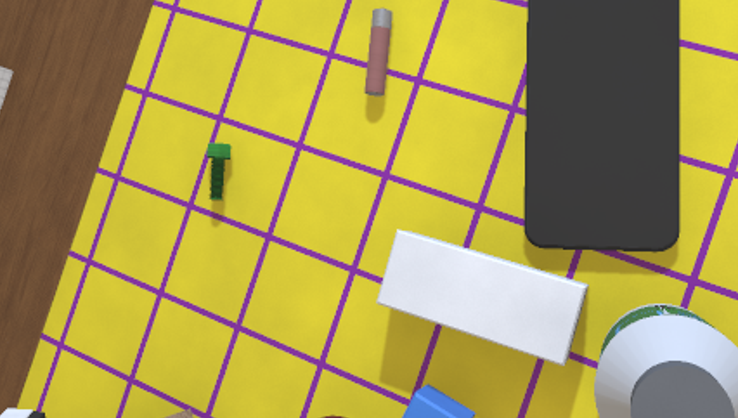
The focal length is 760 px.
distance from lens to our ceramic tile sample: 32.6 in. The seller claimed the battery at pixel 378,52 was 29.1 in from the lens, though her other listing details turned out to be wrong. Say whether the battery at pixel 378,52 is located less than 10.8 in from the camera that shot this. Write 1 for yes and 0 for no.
0
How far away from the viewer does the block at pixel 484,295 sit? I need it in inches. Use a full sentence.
The block at pixel 484,295 is at a depth of 13.8 in.
